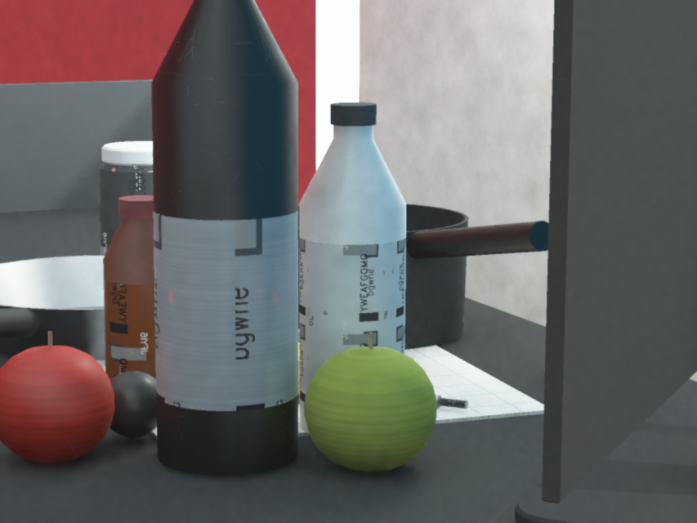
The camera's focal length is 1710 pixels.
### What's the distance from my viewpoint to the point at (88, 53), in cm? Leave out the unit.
508.5

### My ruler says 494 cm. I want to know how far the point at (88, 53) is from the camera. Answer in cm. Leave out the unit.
494

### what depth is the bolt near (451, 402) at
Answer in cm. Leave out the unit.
114.2

